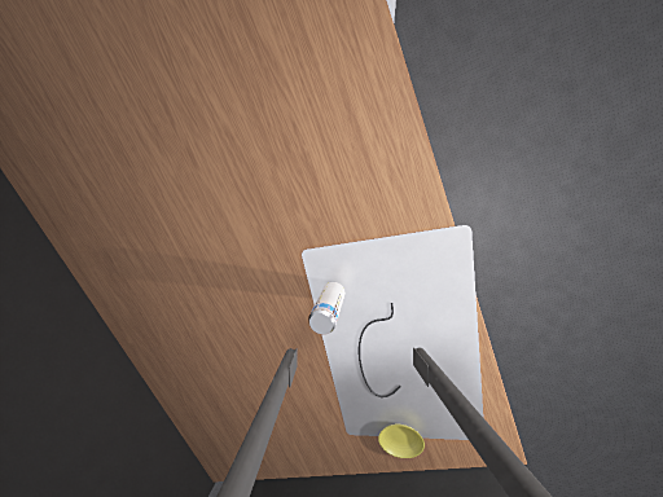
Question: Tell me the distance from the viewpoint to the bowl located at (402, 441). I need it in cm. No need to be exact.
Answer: That's 67 centimetres.

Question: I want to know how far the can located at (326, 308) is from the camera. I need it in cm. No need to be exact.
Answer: Close to 45 centimetres.

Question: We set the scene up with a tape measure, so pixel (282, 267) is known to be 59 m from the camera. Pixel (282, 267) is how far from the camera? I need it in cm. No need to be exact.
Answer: It looks closer to 59 centimetres, so I'd double-check that 59 m.

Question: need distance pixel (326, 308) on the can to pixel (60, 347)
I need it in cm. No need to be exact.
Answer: Around 78 centimetres, point to point.

